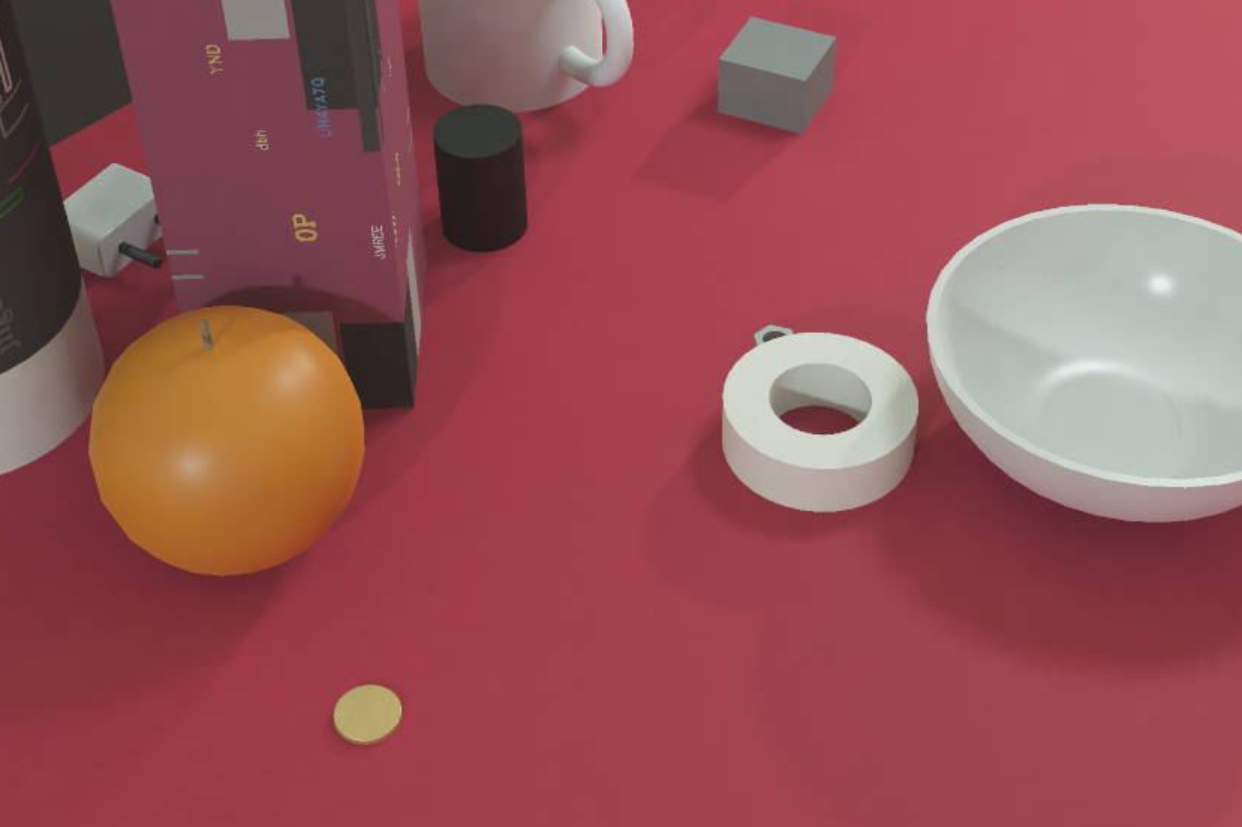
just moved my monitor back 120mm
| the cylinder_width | 30mm |
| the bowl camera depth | 642mm |
